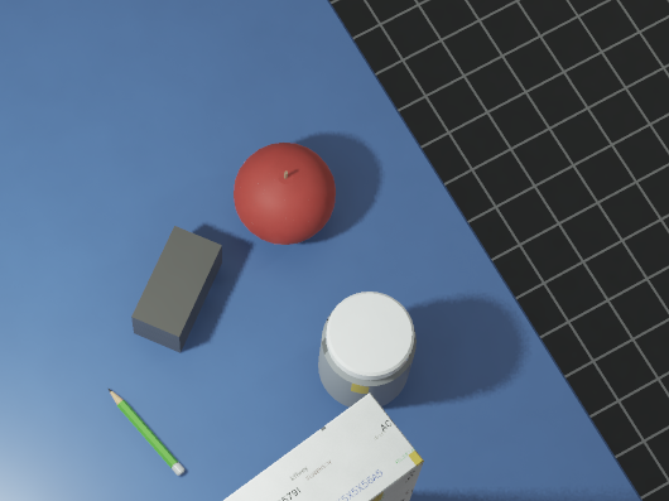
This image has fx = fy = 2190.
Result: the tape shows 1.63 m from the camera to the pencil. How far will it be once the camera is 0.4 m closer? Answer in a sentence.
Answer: It works out to 1.23 m.
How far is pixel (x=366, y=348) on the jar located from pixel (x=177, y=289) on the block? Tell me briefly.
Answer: Straight line: 0.16 m.
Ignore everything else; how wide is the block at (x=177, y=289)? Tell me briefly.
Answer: 0.04 m
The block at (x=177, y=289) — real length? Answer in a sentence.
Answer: It's 0.09 m long.
